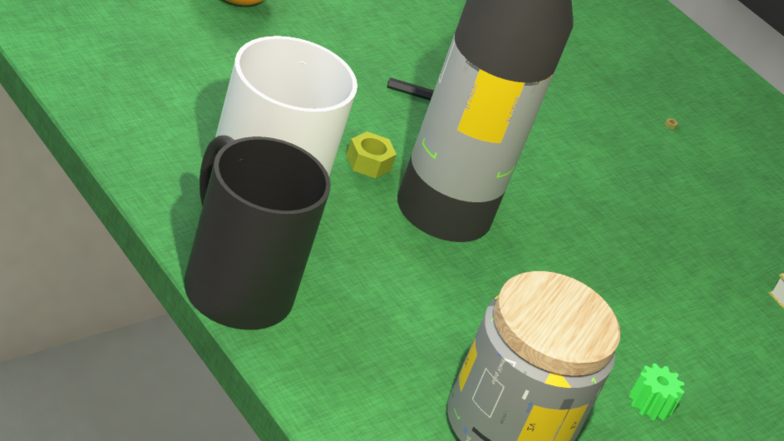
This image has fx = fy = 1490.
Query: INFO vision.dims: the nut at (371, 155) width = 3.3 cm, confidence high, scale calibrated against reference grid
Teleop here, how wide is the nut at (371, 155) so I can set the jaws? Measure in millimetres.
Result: 33 mm.
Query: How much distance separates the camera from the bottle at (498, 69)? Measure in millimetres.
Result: 939 mm.
